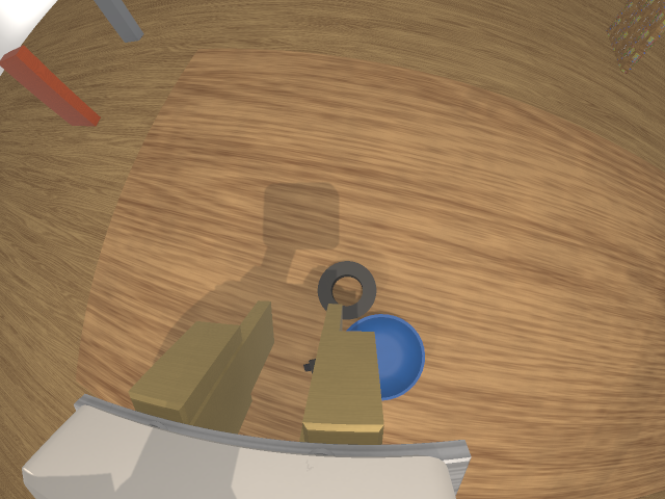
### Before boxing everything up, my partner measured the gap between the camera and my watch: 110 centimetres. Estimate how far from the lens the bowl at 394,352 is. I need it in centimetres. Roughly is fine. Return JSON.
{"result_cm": 31}

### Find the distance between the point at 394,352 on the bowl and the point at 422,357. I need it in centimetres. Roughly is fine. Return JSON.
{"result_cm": 3}

